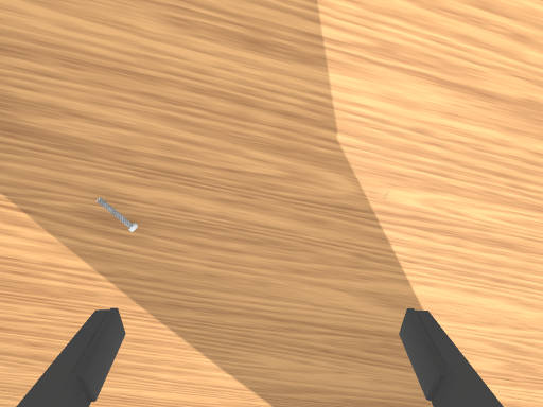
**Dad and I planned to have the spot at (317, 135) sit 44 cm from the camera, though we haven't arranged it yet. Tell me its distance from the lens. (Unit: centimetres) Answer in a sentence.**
The camera is separated from the spot at (317, 135) by 14.4 cm.

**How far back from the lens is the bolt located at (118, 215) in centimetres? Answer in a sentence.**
Along the camera's viewing axis, the bolt located at (118, 215) is 16.2 cm out.

